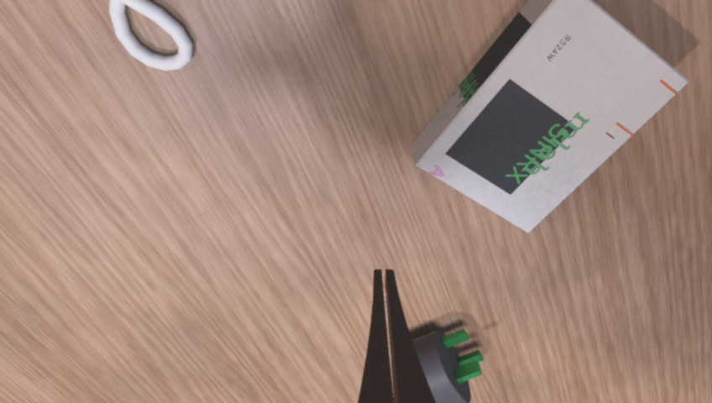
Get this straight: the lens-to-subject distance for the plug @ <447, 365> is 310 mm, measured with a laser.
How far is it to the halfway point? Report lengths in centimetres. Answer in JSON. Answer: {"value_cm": 15.5}
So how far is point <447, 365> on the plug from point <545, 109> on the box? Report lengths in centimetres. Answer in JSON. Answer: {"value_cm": 16.2}
